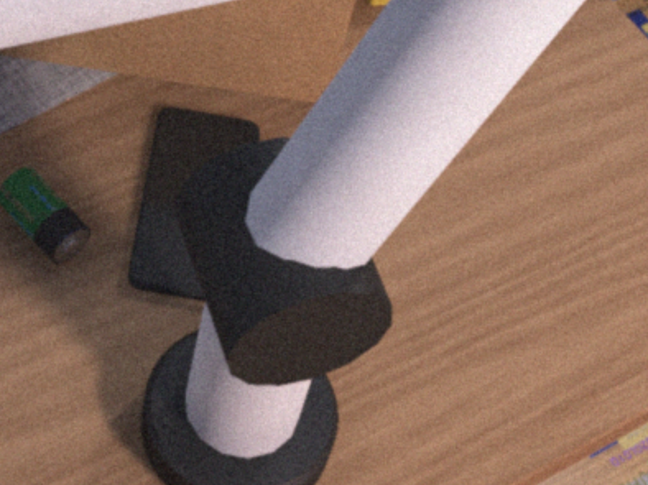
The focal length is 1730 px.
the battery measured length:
68 mm
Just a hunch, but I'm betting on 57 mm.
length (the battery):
68 mm
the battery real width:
31 mm
